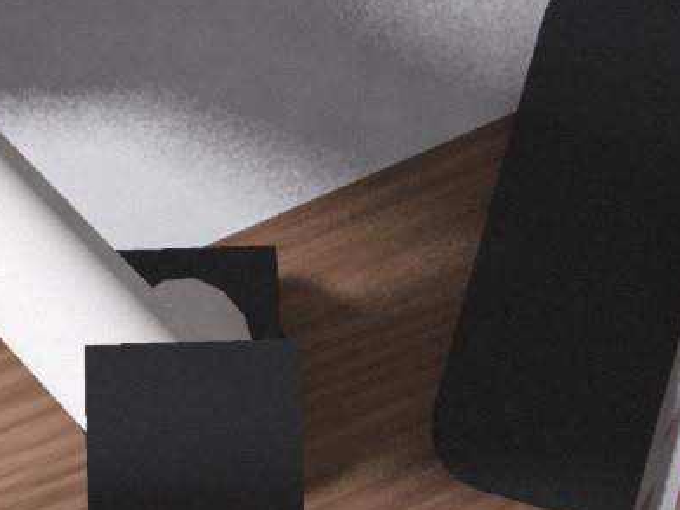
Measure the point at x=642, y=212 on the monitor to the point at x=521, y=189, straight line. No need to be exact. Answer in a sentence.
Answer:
Measured in 3D, the distance from the point at x=642, y=212 on the monitor to the point at x=521, y=189 is 5 cm.
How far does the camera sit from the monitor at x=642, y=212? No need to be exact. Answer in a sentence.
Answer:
The distance between the lens and the monitor at x=642, y=212 is 168 cm.
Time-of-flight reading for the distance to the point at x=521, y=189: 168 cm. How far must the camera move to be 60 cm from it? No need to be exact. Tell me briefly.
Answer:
That comes to 108 cm.
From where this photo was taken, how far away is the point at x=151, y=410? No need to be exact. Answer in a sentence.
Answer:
The distance between the lens and the point at x=151, y=410 is 137 cm.
